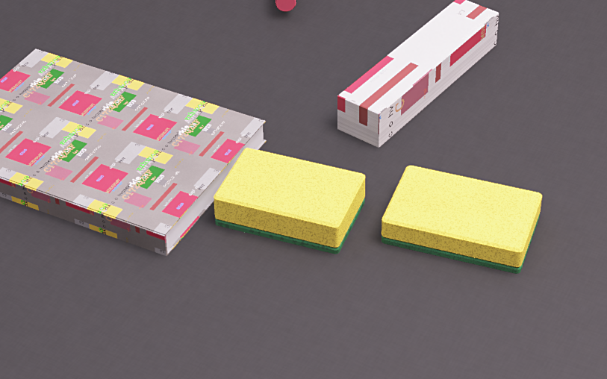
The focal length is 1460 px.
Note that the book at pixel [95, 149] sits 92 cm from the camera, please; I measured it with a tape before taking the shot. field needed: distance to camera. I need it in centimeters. 92
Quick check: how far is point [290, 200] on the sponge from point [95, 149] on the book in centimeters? 13.6
